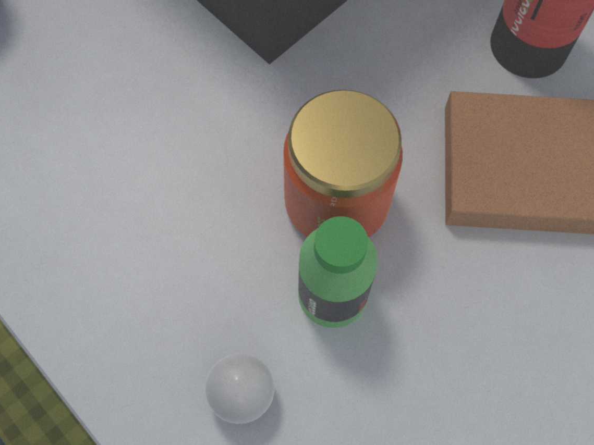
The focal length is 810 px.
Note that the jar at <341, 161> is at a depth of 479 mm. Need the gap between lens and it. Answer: 479 mm.
